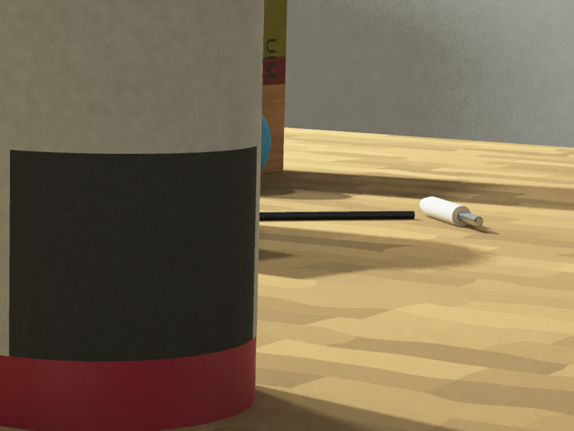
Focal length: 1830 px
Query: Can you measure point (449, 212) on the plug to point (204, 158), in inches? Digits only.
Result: 14.1
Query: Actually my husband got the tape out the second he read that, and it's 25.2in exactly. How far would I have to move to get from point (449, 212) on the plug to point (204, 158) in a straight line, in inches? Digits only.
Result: 25.2
